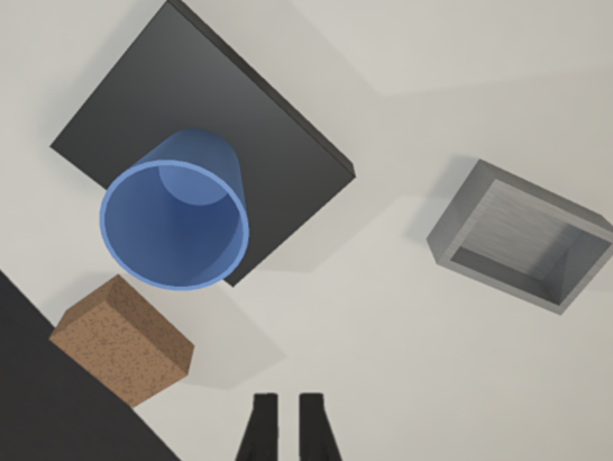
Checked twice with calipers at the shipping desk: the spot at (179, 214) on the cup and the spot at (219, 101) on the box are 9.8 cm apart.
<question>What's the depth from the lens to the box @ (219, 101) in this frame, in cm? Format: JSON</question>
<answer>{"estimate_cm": 43.6}</answer>
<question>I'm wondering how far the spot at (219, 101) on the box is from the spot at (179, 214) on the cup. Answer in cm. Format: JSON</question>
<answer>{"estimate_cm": 9.8}</answer>
